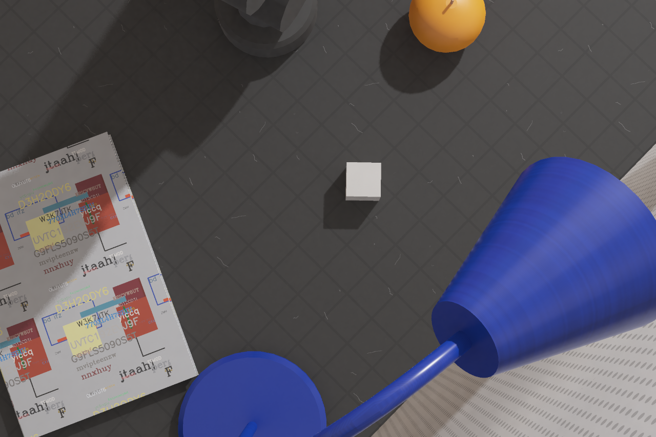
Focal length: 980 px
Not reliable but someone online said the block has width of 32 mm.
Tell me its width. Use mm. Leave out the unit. 30
